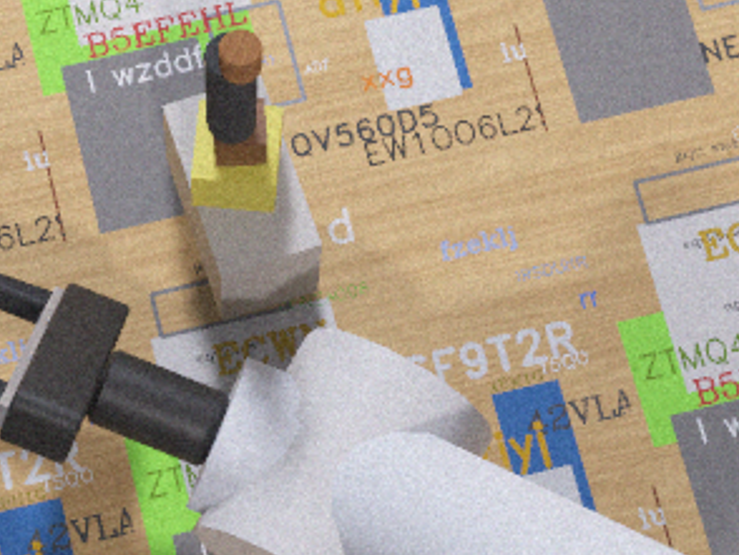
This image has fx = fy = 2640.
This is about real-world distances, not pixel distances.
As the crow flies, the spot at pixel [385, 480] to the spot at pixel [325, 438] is 0.05 metres.
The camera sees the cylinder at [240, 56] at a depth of 1.22 metres.
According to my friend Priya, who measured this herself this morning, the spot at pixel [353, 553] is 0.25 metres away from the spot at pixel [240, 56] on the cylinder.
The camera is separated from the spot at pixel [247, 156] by 1.32 metres.
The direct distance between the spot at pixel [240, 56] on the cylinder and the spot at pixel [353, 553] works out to 0.25 metres.
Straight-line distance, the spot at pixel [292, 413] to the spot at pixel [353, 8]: 0.29 metres.
